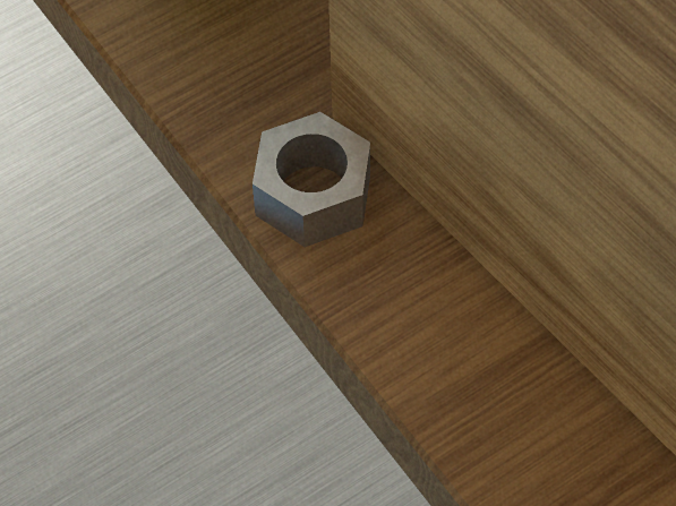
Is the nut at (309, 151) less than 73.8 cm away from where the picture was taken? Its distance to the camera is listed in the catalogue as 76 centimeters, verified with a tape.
no

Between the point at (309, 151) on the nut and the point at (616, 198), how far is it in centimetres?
17 cm

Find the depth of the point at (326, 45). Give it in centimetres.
80.1 cm

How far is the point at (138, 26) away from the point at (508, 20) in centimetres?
23.6 cm

